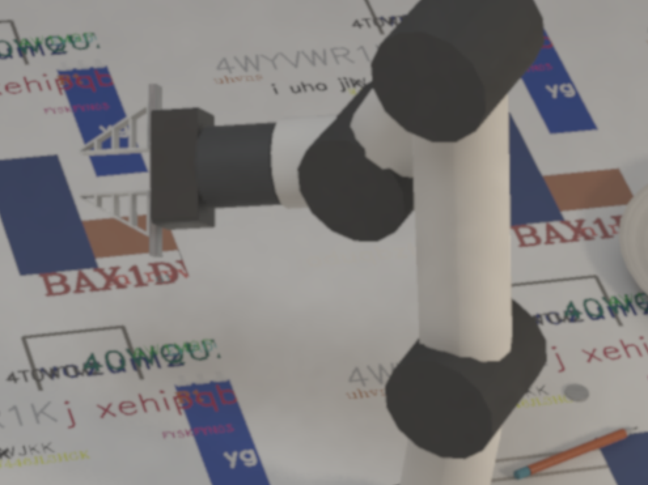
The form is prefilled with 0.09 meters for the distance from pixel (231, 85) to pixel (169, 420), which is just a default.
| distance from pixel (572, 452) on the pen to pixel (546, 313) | 0.17 meters |
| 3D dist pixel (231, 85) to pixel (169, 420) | 0.42 meters |
